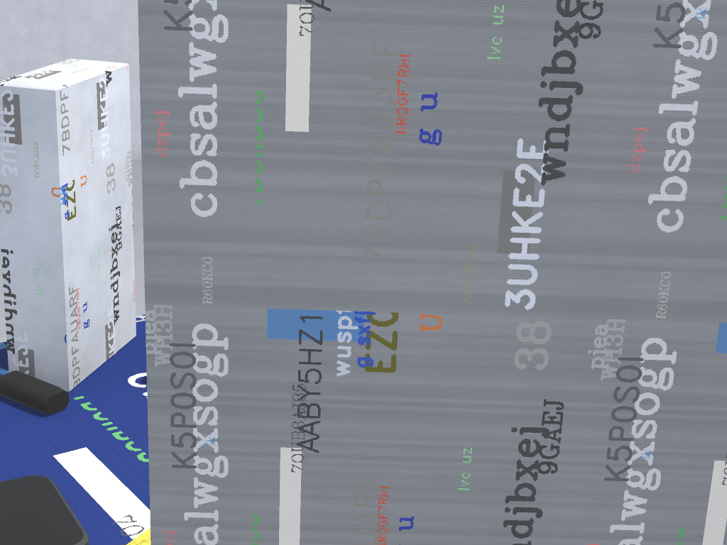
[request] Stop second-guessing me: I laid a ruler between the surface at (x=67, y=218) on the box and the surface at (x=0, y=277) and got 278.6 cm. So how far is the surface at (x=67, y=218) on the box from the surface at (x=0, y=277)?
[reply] 278.6 cm
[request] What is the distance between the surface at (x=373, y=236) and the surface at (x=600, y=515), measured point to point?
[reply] 10.9 cm
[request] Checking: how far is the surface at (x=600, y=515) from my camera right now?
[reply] 36 cm
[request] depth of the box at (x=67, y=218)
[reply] 77.5 cm
